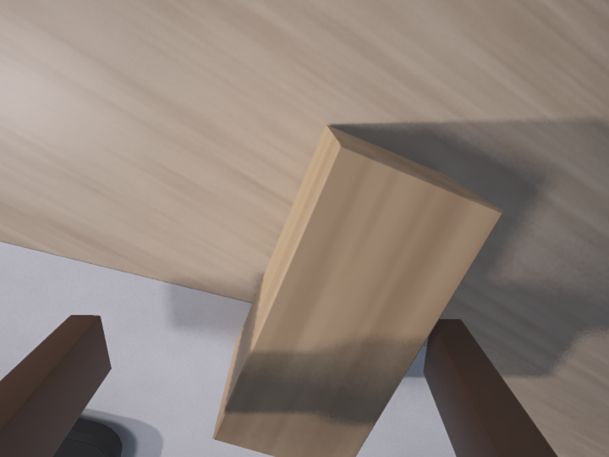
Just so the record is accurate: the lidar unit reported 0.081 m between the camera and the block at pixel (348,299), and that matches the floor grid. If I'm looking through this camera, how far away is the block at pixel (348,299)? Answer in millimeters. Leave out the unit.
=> 81
